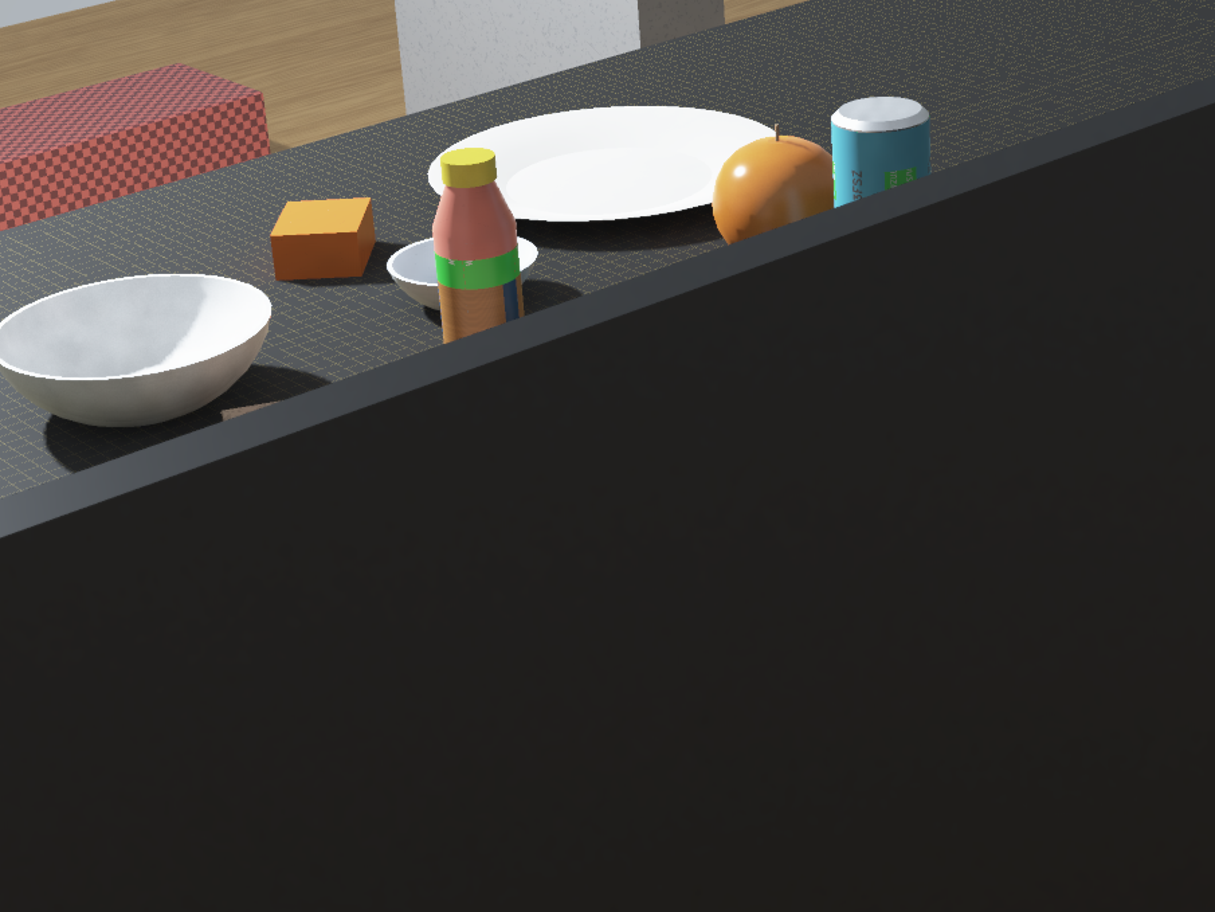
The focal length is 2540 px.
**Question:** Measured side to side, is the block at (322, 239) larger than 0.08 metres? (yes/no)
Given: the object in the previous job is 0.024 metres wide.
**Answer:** No

